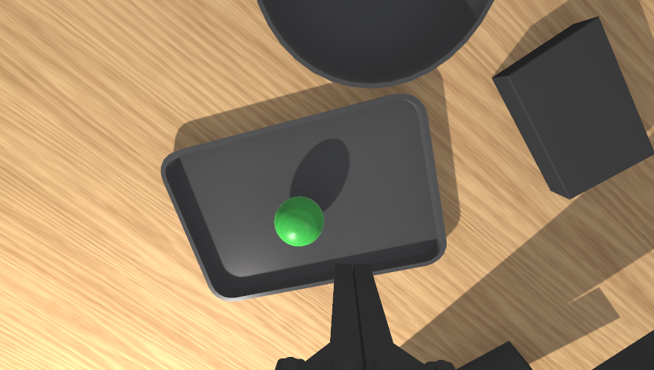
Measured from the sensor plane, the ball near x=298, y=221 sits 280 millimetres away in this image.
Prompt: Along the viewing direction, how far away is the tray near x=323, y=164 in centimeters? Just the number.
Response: 31.4

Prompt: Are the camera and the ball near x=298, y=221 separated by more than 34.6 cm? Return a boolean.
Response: False

